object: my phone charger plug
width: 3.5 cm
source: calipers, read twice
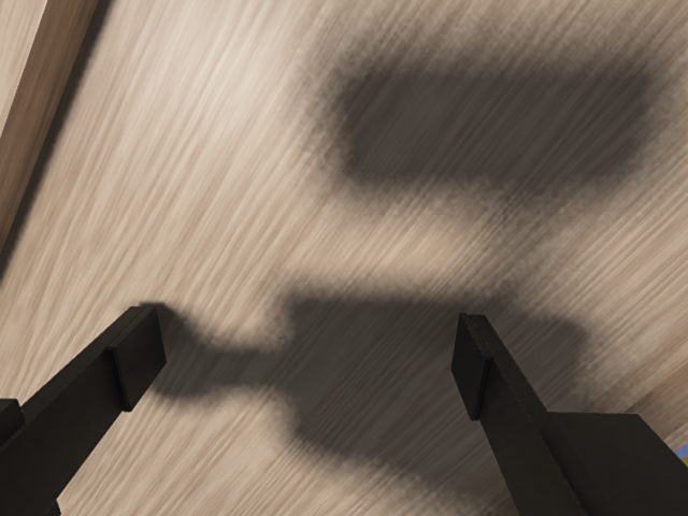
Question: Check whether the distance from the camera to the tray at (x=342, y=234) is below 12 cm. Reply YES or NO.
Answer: YES

